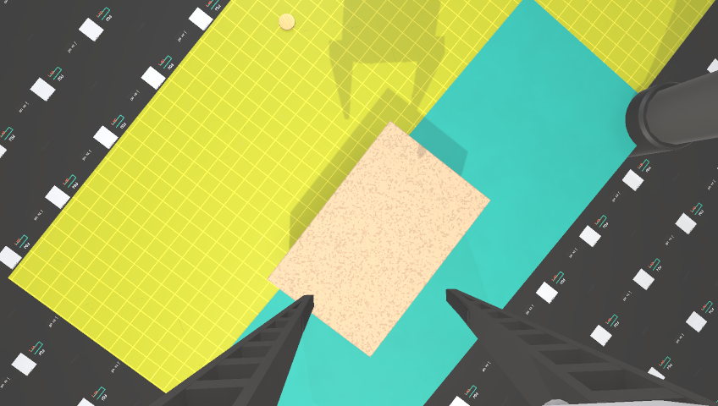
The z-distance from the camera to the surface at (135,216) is 35 cm.
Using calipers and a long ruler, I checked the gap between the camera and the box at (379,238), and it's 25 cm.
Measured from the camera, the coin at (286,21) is 33 cm away.
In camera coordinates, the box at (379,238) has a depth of 25 cm.
